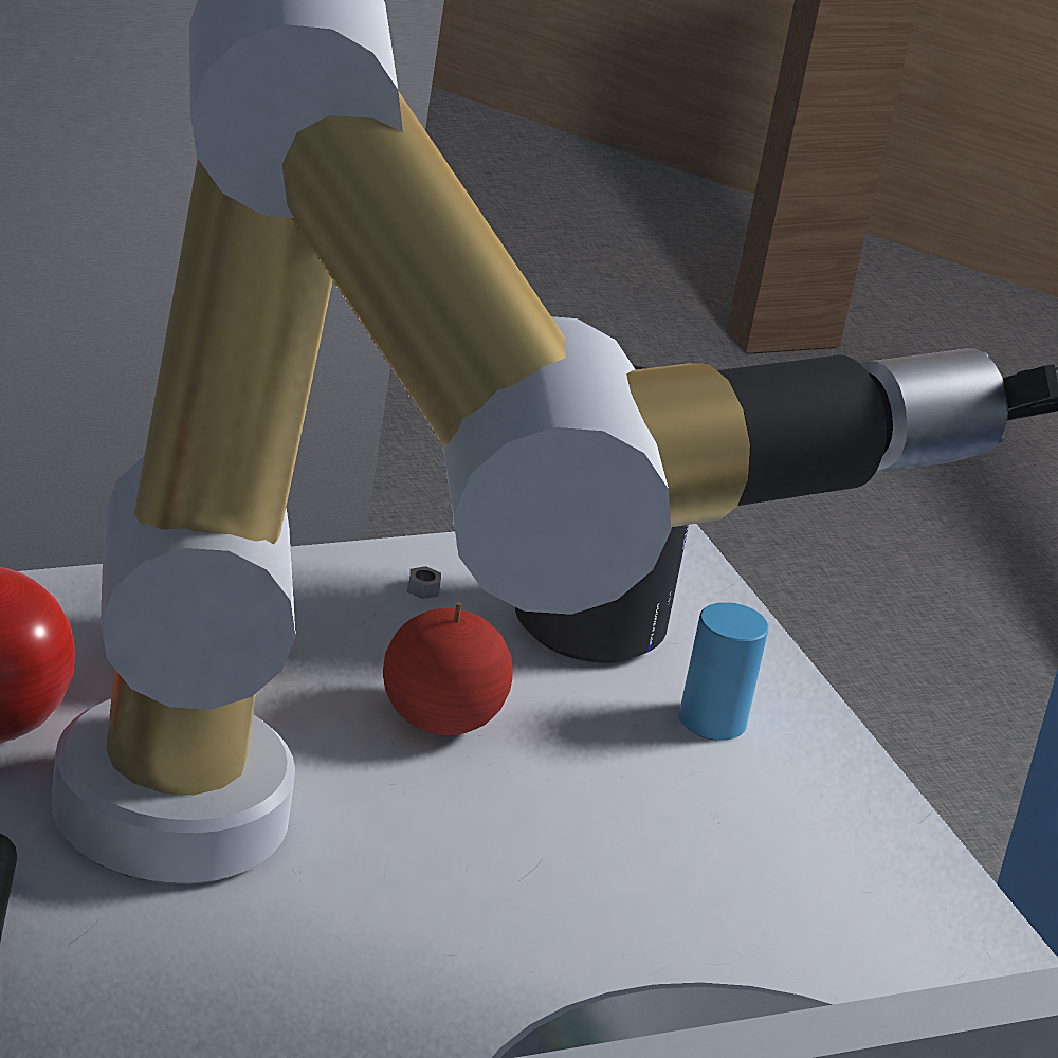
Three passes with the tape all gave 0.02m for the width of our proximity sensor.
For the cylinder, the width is 0.03m.
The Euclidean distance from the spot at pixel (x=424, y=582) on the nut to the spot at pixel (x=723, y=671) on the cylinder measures 0.18m.
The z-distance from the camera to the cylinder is 1.52m.
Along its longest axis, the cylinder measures 0.07m.
